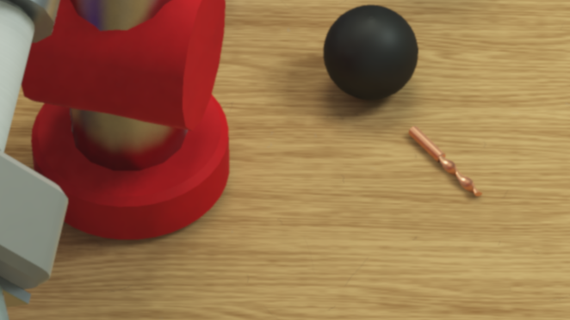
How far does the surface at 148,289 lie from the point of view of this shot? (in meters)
About 1.8 metres
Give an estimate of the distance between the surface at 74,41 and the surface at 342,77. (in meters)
About 0.2 metres
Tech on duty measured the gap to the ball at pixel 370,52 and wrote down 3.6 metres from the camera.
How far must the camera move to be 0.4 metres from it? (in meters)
3.2 metres
